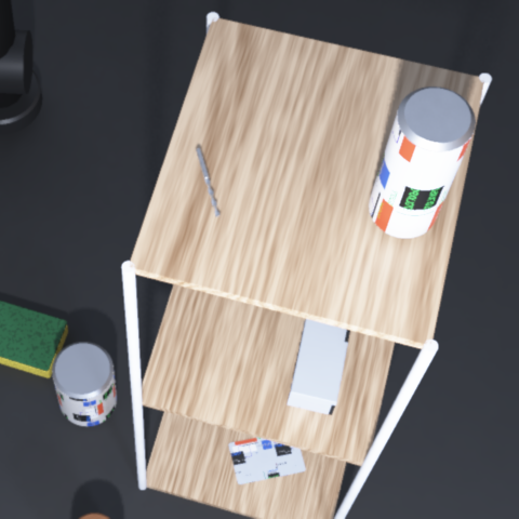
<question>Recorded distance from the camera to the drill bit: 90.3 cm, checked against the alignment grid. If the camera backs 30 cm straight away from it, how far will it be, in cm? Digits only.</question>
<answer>120.3</answer>
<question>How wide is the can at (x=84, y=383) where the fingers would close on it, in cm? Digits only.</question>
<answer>6.9</answer>
